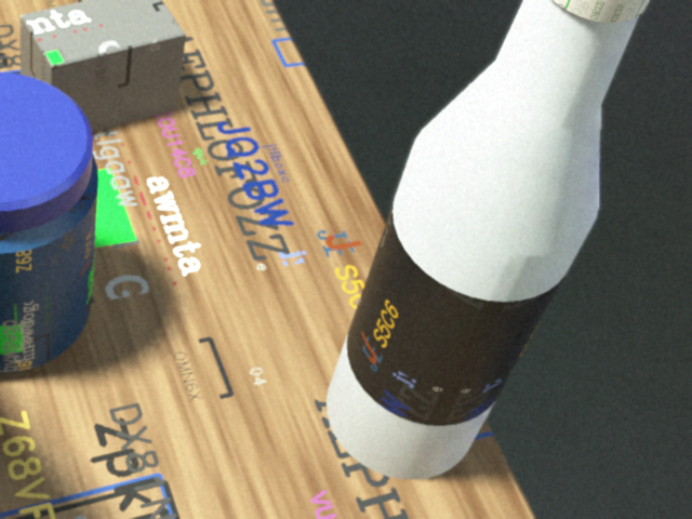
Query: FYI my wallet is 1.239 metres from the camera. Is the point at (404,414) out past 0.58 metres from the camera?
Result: No
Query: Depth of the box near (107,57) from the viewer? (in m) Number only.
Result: 0.508
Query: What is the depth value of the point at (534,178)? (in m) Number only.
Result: 0.344
